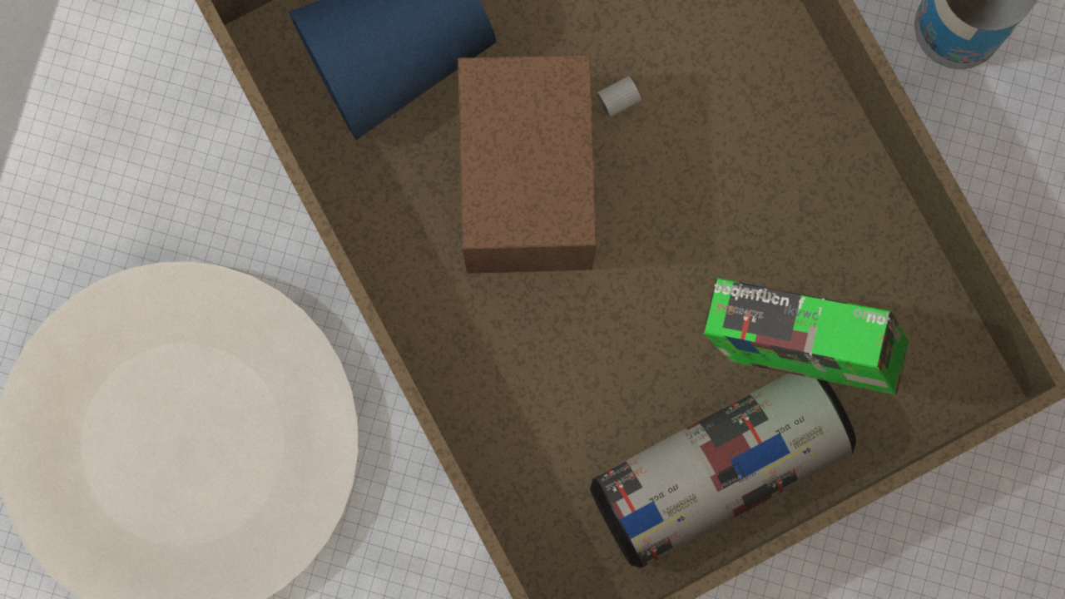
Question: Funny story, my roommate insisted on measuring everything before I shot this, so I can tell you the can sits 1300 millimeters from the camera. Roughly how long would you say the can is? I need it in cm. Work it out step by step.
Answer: Distance ≈ 130.0 cm (given)
Edge pixels: (608, 527), (840, 402)
Apparent size = √((840 - 608)² + (527 - 402)²) = 264 px
Focal length ≈ 2320 px
Physical size = distance · apparent size / focal length = 130.0 · 264 / 2320 = 14.8 cm
